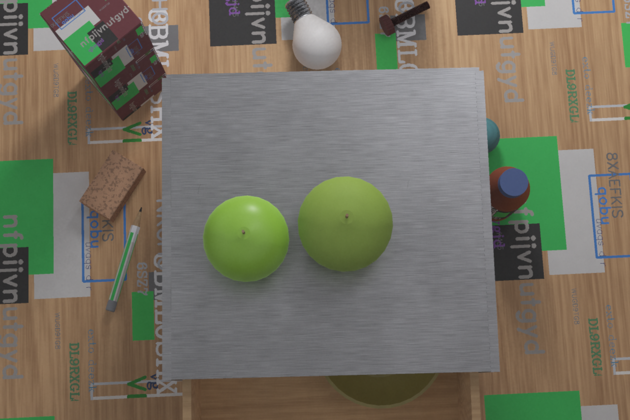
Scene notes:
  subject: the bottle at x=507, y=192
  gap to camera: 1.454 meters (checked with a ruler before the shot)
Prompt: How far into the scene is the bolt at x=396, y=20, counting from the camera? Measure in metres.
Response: Around 1.63 meters

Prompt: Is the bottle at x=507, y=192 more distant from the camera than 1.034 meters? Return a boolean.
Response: True

